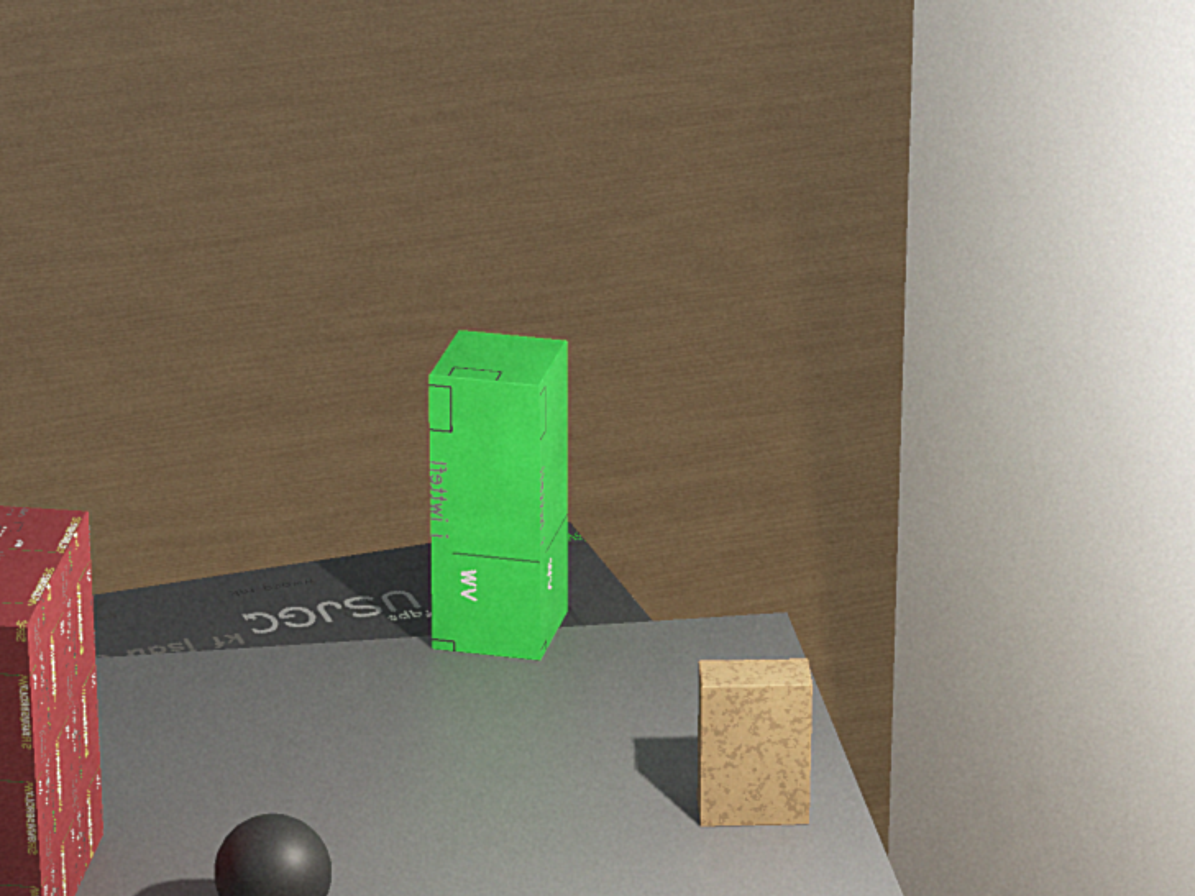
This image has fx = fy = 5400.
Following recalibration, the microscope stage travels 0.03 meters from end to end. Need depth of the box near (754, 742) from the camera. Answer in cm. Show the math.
Real span: about 9.9 cm
Edge pixels: (755, 660), (755, 824)
Span in the image = 824 - 660 = 164 px
Depth = focal length * real span / span in the image = 5400 * 9.9 / 164 = 326.0 cm
